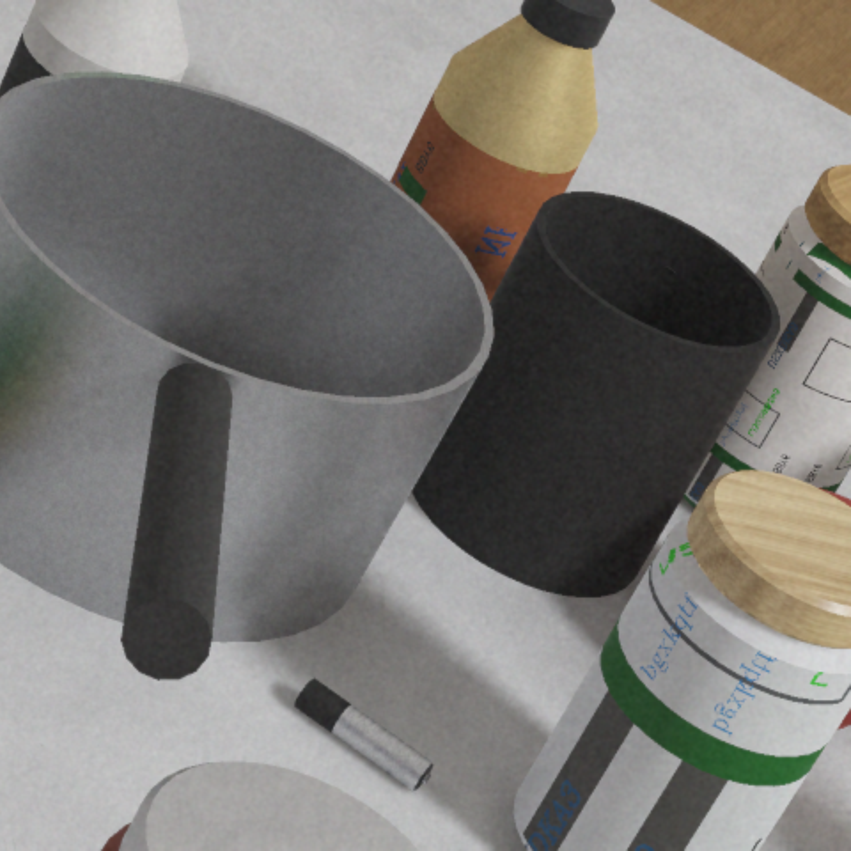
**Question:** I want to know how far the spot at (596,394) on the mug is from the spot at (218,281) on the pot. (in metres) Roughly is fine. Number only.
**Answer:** 0.14

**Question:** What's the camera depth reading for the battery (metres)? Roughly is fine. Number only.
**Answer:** 1.01

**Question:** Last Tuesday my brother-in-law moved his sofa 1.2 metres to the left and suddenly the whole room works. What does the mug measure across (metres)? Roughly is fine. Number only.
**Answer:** 0.08

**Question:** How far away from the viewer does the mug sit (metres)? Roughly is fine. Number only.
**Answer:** 1.09

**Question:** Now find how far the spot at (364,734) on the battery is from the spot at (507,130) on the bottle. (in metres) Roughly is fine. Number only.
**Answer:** 0.26

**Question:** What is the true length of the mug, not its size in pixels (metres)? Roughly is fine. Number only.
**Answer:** 0.13

